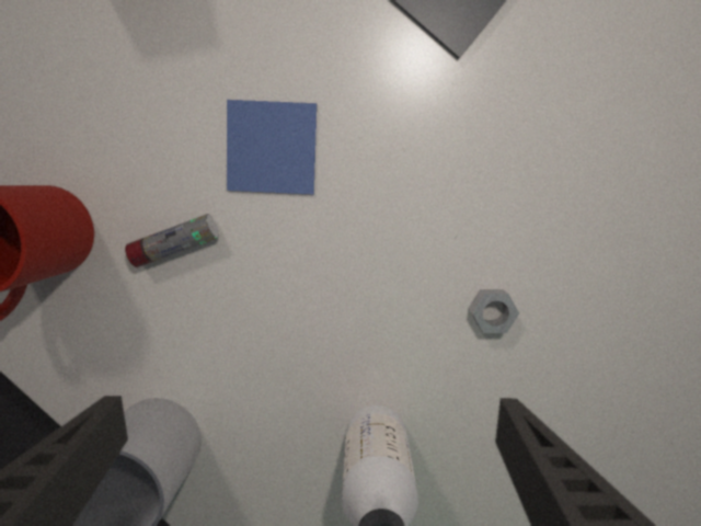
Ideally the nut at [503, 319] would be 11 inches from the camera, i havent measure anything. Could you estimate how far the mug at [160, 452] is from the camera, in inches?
14 inches
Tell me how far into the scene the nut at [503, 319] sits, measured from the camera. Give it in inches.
15 inches
